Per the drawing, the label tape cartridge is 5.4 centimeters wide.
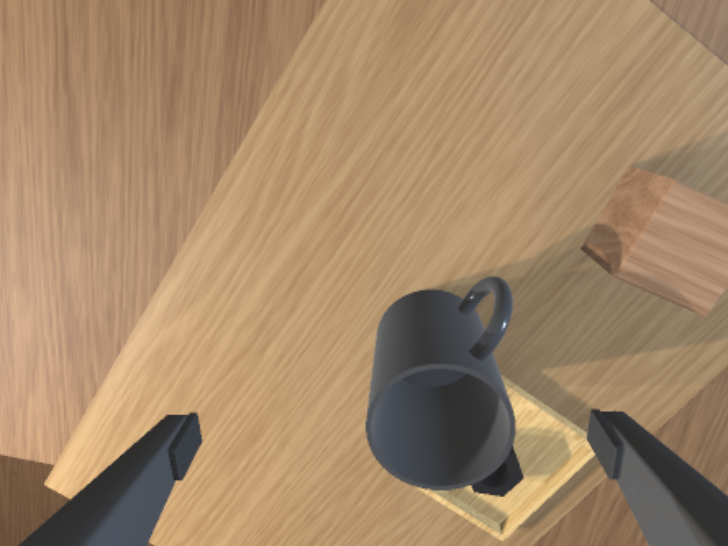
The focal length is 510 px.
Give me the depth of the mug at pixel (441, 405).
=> 35.2 centimeters
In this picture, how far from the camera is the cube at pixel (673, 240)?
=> 27.4 centimeters
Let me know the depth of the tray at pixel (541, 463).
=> 39.2 centimeters
